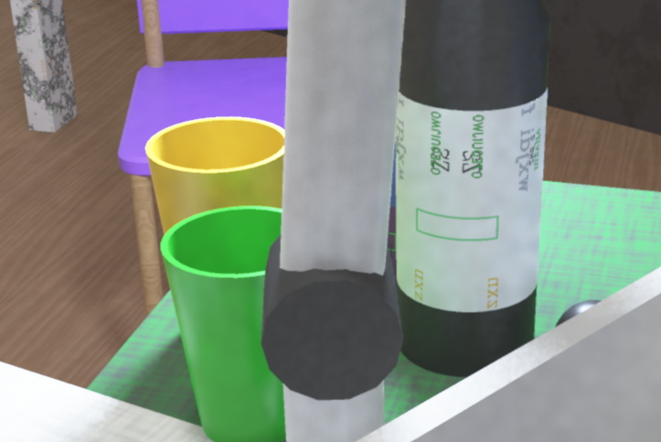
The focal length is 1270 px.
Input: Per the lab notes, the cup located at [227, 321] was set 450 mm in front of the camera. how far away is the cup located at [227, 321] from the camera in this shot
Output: 450 mm
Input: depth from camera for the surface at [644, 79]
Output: 2334 mm
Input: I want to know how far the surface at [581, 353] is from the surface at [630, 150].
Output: 1982 mm
